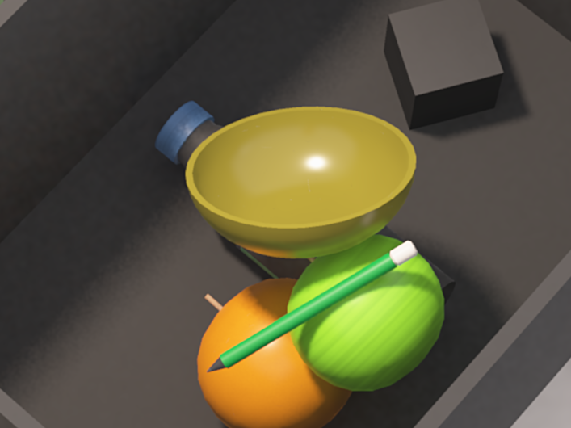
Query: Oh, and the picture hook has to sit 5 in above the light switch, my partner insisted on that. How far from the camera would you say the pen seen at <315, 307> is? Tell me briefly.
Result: Estimated at 43.5 in.
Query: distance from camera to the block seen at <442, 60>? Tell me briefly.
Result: The depth is 49.7 in.
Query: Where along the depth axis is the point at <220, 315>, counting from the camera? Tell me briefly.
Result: Looks like 46.8 in.
